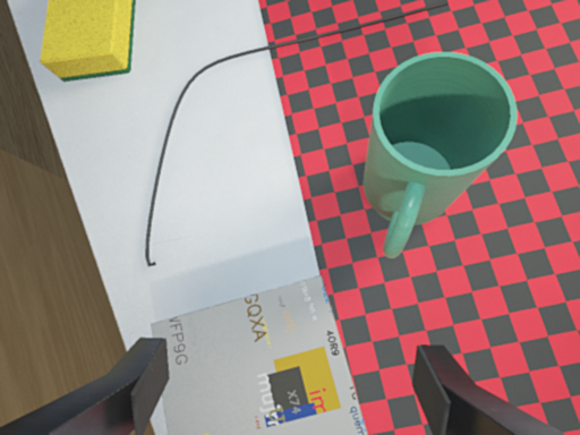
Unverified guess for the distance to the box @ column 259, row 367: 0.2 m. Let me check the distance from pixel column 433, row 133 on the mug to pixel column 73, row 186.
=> Roughly 0.308 m.
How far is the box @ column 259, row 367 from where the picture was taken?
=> Roughly 0.255 m.
